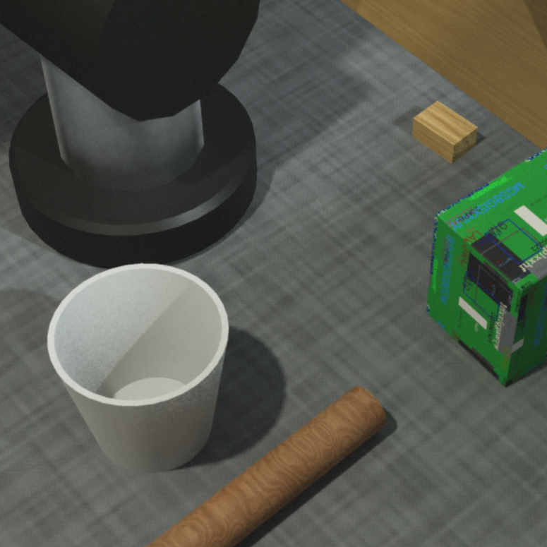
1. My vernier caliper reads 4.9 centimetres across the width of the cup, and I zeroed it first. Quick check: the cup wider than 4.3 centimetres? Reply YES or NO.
YES.
